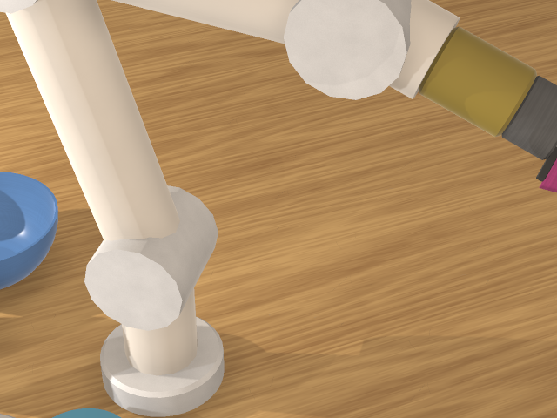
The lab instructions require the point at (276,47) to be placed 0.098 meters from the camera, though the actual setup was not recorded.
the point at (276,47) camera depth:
1.678 meters
